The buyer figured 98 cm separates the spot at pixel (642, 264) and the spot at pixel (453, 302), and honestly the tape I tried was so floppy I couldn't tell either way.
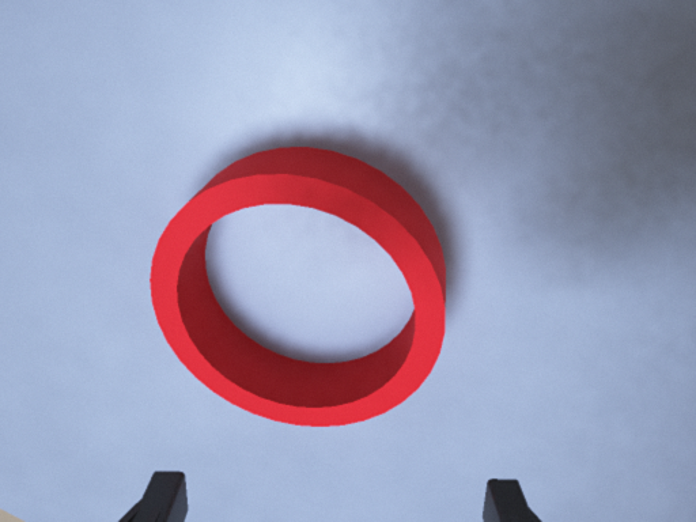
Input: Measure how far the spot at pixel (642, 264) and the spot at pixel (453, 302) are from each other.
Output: Approx. 6 cm.
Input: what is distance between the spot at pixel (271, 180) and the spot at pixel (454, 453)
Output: Approx. 13.9 cm.
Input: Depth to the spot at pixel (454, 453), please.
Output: Approx. 22.6 cm.
